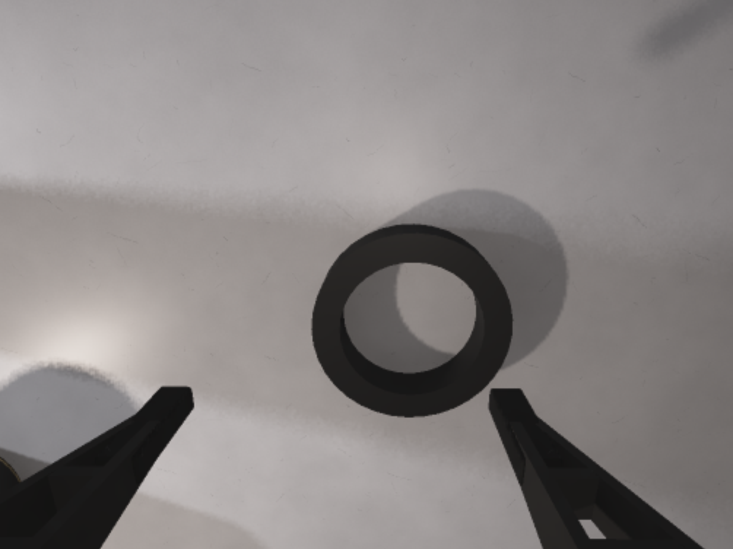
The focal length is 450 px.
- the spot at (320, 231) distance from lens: 9.7 inches
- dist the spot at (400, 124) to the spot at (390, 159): 0.7 inches
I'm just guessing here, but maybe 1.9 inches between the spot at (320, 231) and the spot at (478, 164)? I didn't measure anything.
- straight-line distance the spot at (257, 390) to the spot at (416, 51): 8.2 inches
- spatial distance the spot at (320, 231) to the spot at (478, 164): 3.5 inches
